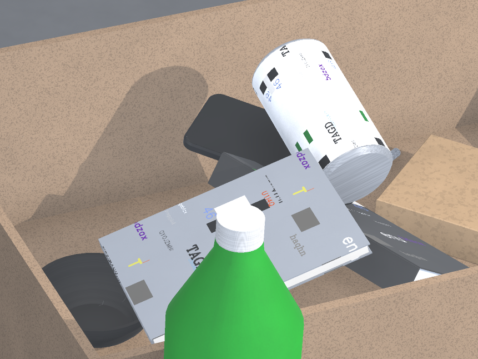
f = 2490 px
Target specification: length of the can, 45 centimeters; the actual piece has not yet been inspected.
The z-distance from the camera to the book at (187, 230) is 185 centimeters.
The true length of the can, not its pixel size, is 13 centimeters.
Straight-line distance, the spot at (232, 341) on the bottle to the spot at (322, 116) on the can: 39 centimeters.
